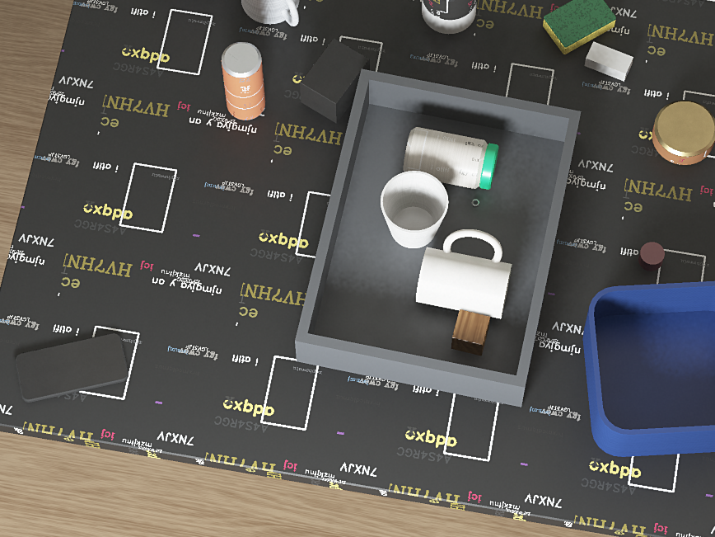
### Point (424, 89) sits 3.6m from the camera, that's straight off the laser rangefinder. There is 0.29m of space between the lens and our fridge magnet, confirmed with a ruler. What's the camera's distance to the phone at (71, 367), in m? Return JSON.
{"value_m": 3.51}

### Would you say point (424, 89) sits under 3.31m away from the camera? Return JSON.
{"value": false}

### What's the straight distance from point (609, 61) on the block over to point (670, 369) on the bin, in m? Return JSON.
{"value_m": 0.51}

